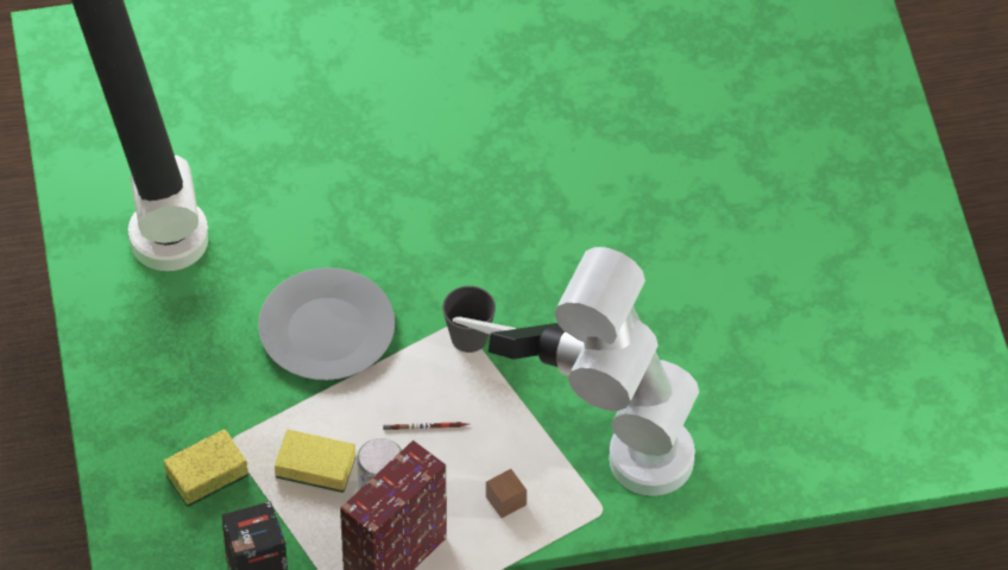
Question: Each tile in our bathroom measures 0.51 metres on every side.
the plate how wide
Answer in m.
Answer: 0.2

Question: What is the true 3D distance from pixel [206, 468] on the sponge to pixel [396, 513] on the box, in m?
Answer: 0.35

